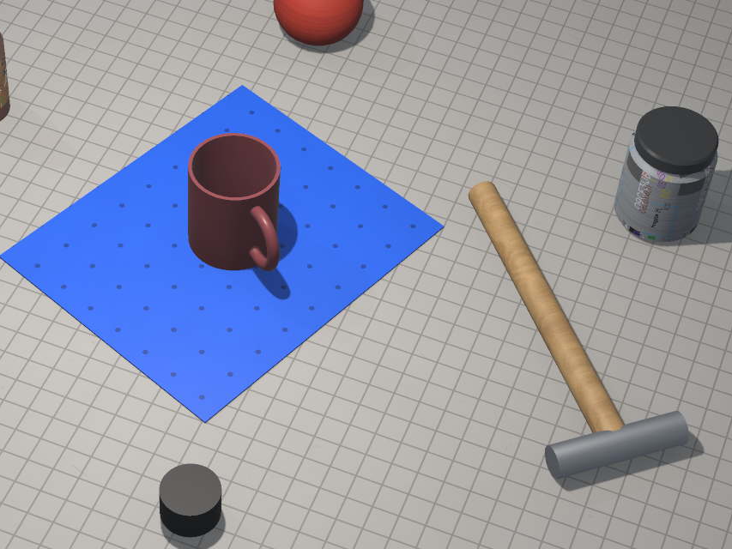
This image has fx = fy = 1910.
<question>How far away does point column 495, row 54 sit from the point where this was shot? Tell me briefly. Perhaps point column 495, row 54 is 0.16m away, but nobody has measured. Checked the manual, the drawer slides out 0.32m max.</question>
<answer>The depth of point column 495, row 54 is 1.77m.</answer>
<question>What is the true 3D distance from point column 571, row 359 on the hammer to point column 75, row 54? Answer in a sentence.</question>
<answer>Between point column 571, row 359 on the hammer and point column 75, row 54, the distance is 0.55m.</answer>
